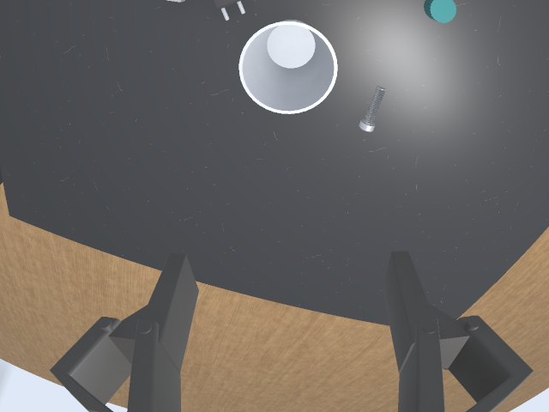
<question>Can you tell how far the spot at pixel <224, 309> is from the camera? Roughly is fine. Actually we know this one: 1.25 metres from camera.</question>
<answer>1.25 metres</answer>
